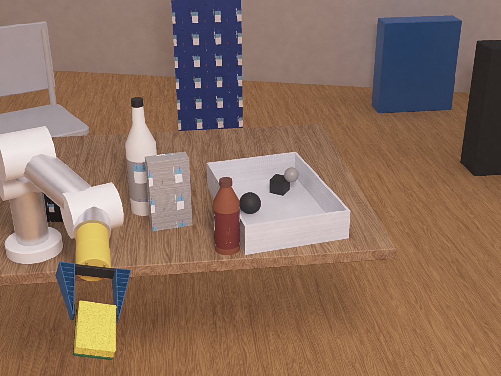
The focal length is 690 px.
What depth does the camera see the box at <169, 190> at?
168 cm

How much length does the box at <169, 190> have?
19 cm

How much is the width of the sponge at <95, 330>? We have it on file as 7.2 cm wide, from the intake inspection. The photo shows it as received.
7.2 cm

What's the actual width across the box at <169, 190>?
10.6 cm

